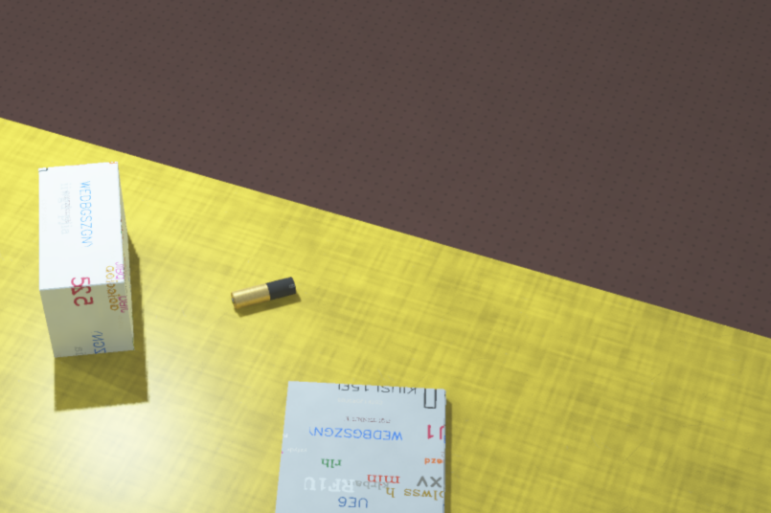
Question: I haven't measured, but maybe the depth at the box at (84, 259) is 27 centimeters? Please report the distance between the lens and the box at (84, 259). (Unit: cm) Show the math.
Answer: Actual size ≈ 14.9 cm
Edges: (77, 166), (88, 353)
Size in pixels = √((88 − 77)² + (353 − 166)²) = 187 px
Focal length ≈ 1420 px
Depth = focal length × actual size / size in pixels = 1420 × 14.9 / 187 = 113.1 cm
